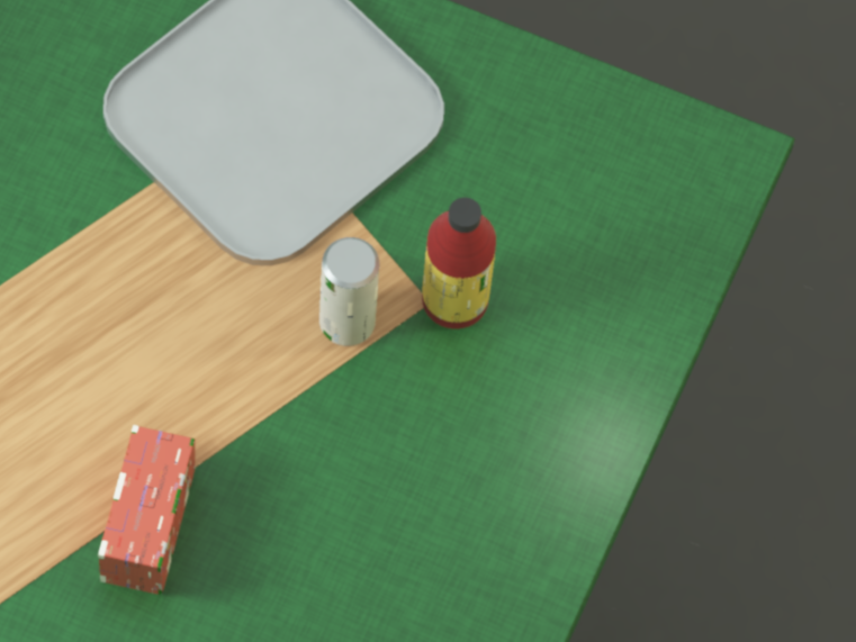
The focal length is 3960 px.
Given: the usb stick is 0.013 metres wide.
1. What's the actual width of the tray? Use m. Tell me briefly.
For the tray, the width is 0.28 metres.
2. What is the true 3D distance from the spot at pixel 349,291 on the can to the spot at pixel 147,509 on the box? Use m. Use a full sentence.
The distance from the spot at pixel 349,291 on the can to the spot at pixel 147,509 on the box is 0.27 metres.
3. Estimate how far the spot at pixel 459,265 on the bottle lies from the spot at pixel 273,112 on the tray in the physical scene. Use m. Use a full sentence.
Measured point to point, the spot at pixel 273,112 on the tray and the spot at pixel 459,265 on the bottle are 0.31 metres apart.
